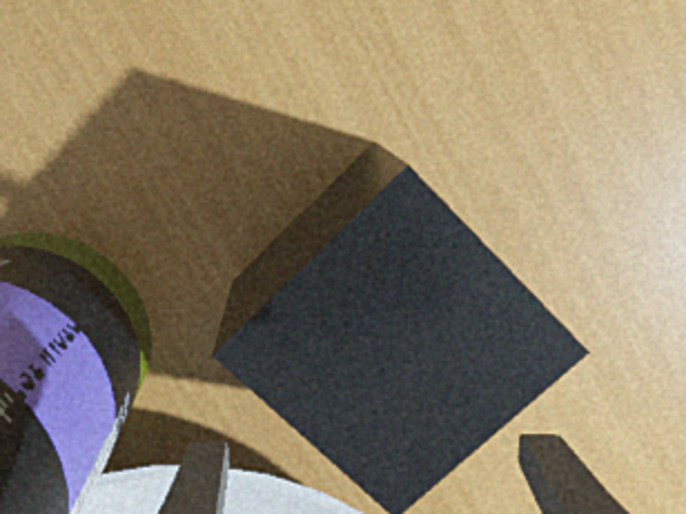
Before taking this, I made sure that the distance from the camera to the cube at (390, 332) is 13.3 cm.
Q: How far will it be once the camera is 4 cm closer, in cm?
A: 9.3 cm
